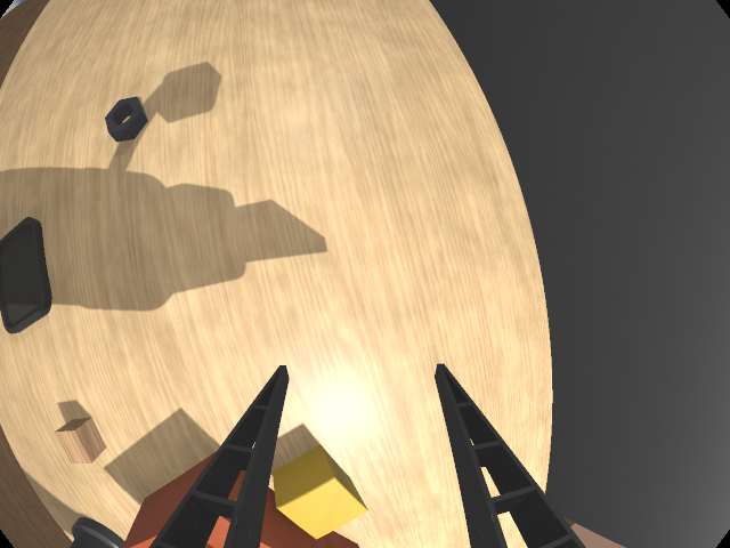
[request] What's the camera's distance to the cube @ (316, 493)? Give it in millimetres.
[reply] 163 mm
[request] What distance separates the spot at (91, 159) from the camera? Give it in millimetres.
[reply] 159 mm
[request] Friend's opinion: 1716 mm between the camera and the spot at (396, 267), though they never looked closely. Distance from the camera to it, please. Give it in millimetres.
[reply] 257 mm
